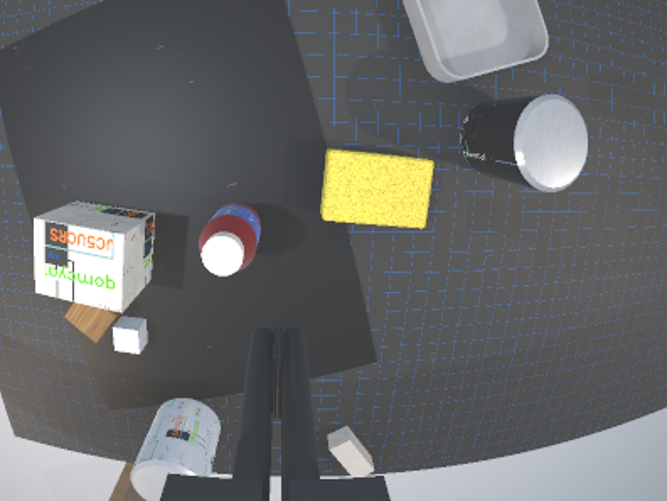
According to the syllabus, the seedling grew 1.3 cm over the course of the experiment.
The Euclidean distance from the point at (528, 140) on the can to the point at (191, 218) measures 29.6 cm.
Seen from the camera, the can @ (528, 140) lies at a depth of 28.3 cm.
